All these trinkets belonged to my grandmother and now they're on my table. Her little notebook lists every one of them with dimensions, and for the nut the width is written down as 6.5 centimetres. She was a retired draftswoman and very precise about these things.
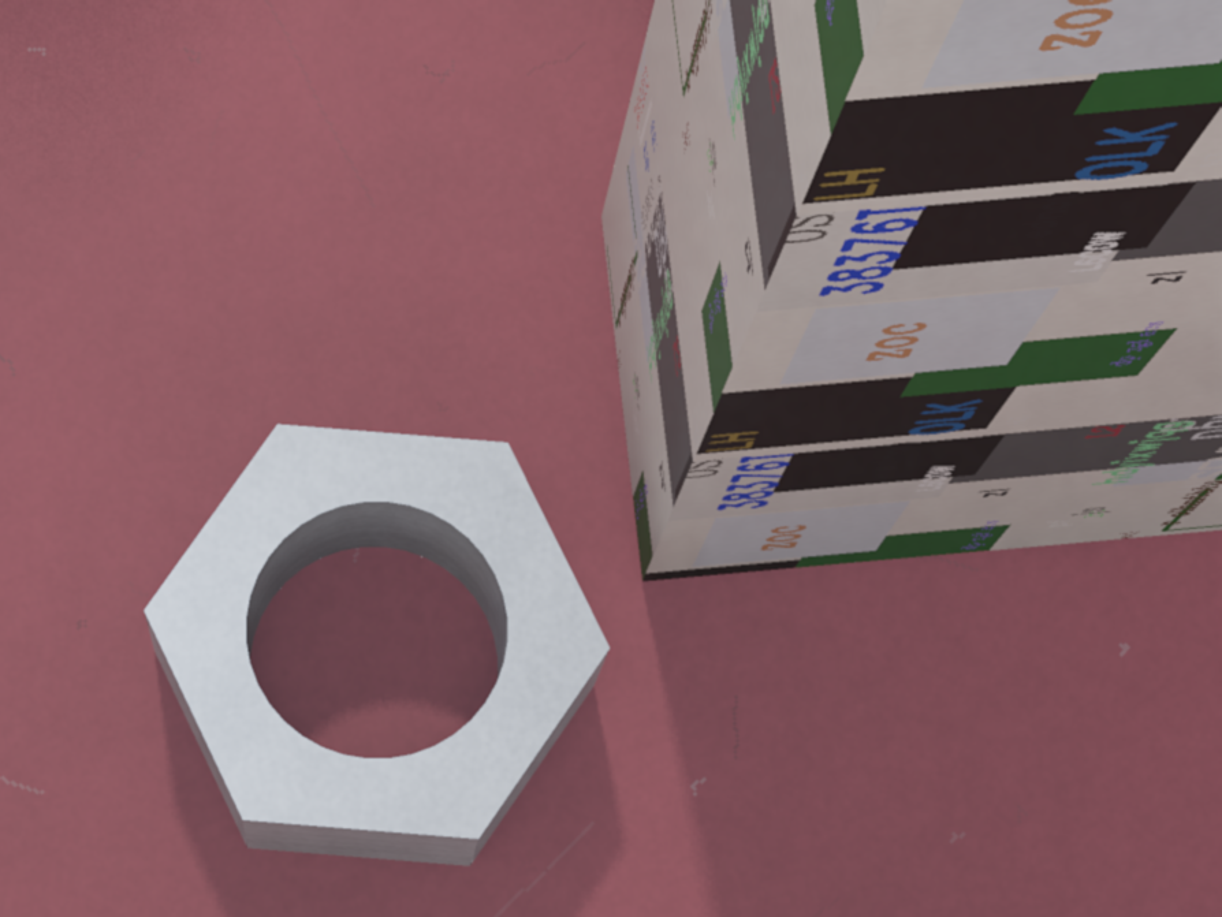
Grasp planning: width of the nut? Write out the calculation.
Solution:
Real size ≈ 6.5 cm (given)
So the width is 6.5 cm.
